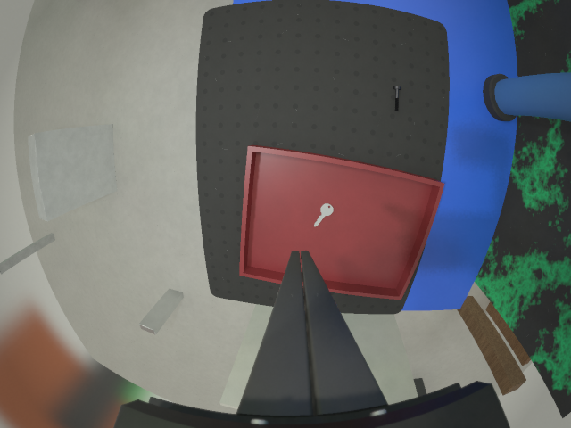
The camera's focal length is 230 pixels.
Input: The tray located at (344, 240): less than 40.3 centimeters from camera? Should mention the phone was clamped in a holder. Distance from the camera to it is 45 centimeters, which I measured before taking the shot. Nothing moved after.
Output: nope
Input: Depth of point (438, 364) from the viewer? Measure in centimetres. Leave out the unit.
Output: 202.3
